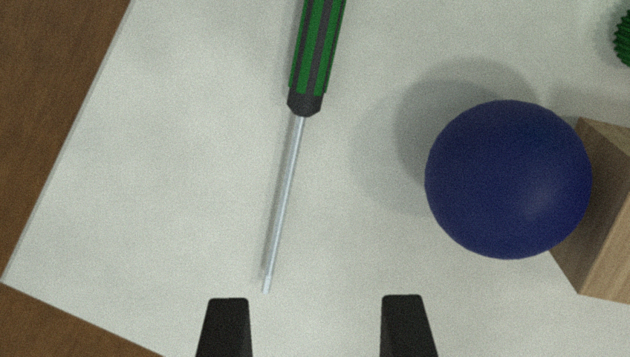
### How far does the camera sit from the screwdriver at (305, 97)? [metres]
0.221 m

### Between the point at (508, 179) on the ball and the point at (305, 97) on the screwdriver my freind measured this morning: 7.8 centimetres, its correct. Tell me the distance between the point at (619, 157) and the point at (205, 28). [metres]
0.155 m

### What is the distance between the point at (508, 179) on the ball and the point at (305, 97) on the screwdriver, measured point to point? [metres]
0.078 m

